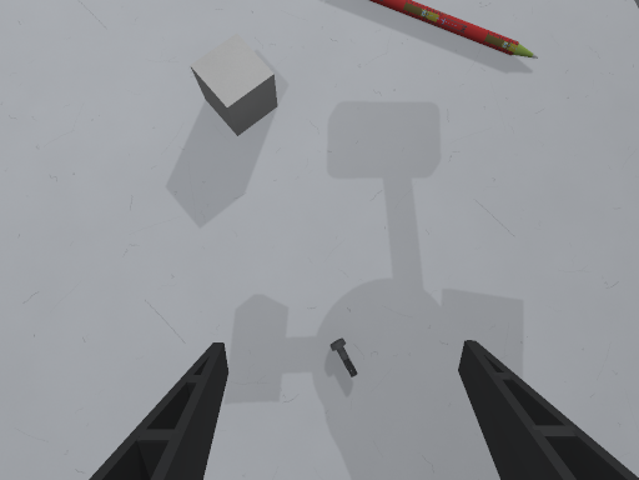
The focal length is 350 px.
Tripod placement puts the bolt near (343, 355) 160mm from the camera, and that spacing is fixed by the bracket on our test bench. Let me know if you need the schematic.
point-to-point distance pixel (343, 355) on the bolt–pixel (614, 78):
220mm
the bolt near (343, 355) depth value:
160mm
